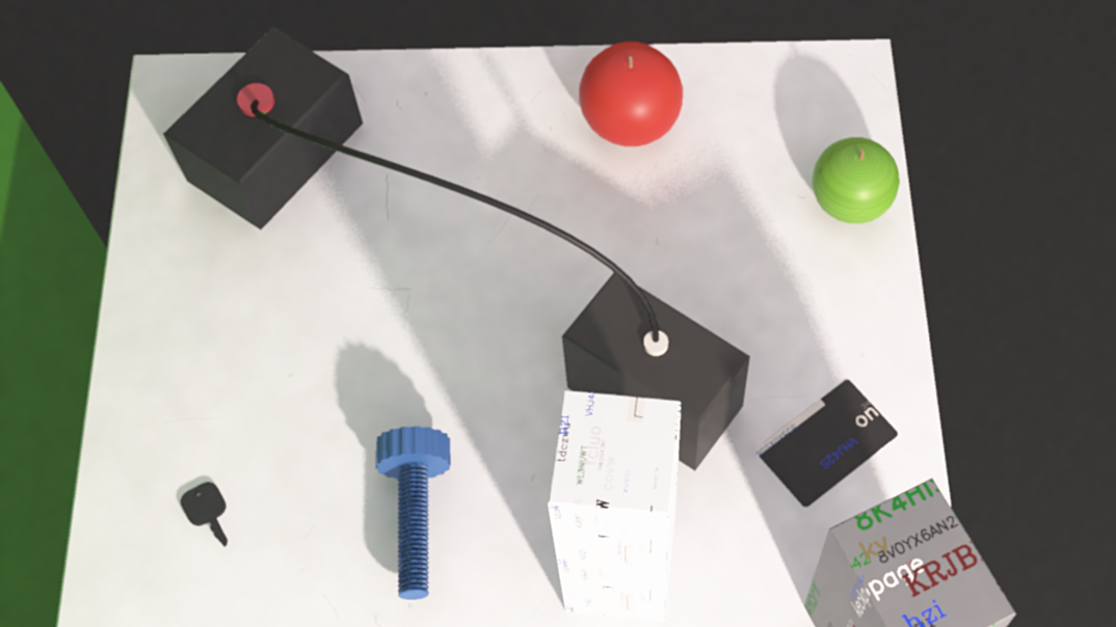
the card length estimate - 85 mm
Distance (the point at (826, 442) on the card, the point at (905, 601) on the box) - 222 mm
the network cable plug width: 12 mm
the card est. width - 53 mm
